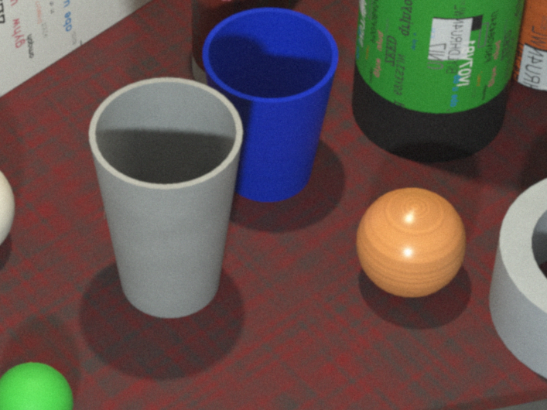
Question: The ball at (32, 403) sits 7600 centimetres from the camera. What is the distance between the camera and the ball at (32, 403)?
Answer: That 7600 centimetres doesn't fit this picture. I'd estimate 87.8 centimetres.

